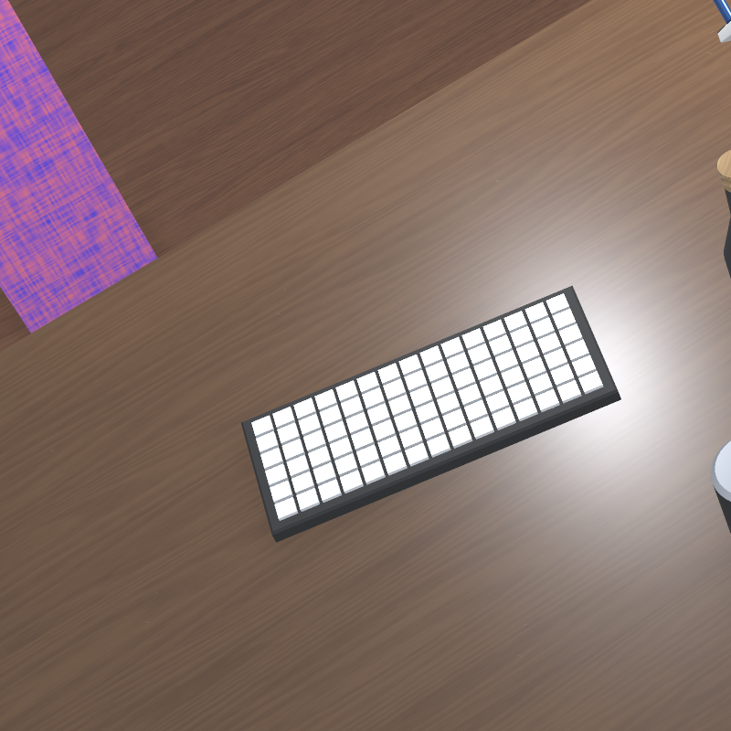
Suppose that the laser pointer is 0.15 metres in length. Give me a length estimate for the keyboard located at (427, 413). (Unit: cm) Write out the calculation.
Distance: about 197.7 cm
Edges: (258, 482), (596, 342)
Apparent size = sqrt((596 - 258)^2 + (482 - 342)^2) = 366 px
Focal length: about 2420 px
Real size = distance * apparent size / focal length = 197.7 * 366 / 2420 = 29.9 cm
